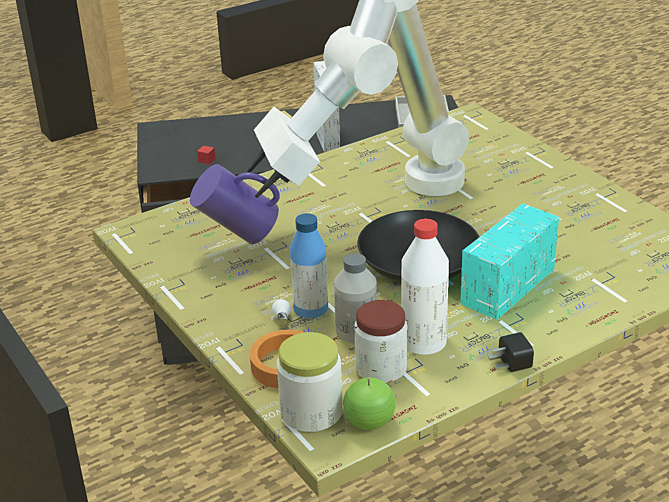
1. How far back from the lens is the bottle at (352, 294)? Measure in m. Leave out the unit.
1.52
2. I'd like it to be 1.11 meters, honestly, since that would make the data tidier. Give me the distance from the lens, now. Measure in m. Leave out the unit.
1.52
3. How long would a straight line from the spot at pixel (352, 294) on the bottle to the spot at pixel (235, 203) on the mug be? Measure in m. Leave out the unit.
0.27
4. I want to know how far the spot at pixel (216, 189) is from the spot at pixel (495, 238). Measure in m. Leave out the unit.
0.41
